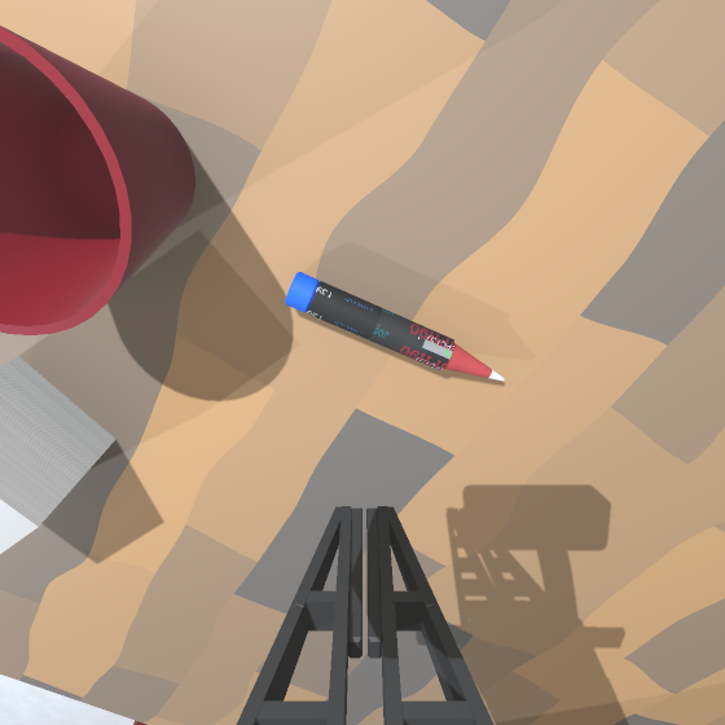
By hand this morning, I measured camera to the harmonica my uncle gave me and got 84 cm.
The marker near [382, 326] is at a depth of 19.8 cm.
